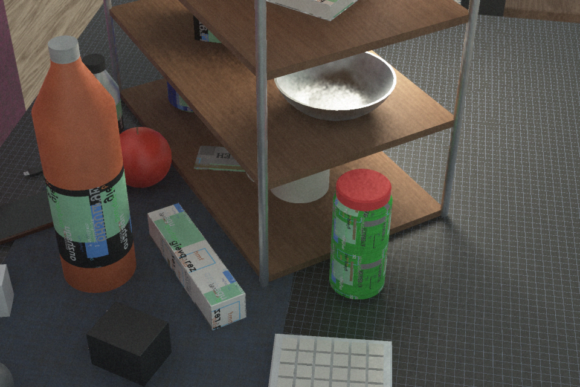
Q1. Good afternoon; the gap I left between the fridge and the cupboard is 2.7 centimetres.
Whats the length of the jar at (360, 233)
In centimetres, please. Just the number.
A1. 15.8

